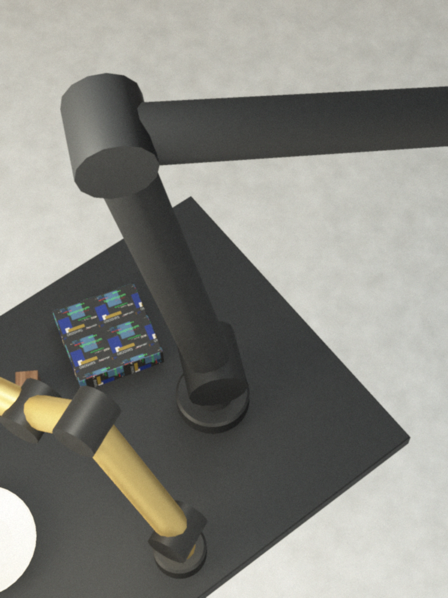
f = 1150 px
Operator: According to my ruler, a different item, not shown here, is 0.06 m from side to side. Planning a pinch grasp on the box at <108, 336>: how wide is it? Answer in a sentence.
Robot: The box at <108, 336> measures 0.14 m across.
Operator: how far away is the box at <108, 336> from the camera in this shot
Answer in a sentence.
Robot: The camera sees the box at <108, 336> at a depth of 1.84 m.
